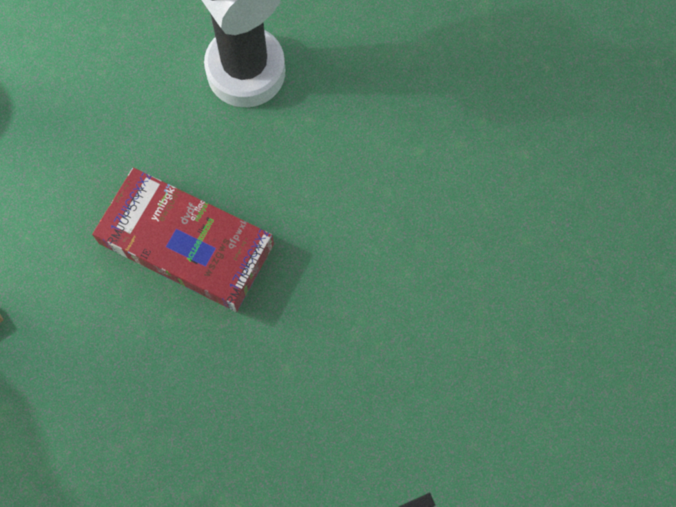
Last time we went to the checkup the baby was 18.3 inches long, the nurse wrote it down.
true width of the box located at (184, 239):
3.5 inches.
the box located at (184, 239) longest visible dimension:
6.9 inches.
